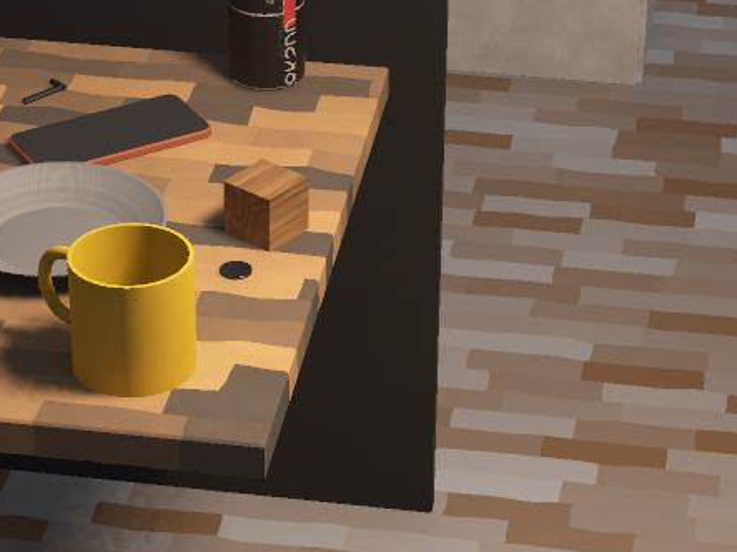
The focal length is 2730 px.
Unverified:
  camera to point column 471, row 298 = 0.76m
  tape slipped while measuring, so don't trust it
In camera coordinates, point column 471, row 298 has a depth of 3.43m.
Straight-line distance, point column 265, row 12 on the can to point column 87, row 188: 0.24m.
